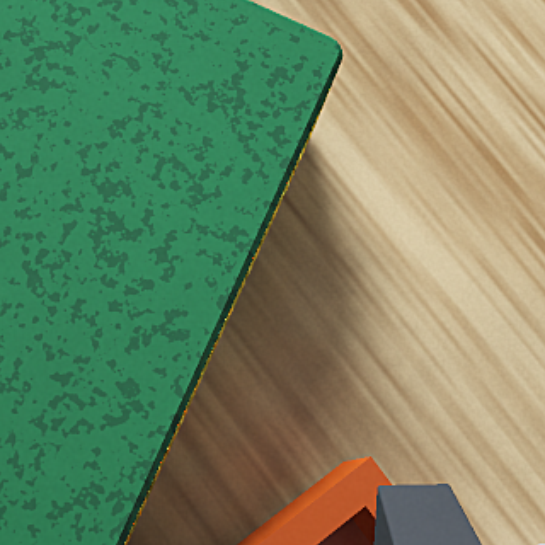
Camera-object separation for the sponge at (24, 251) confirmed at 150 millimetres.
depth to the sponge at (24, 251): 150 millimetres
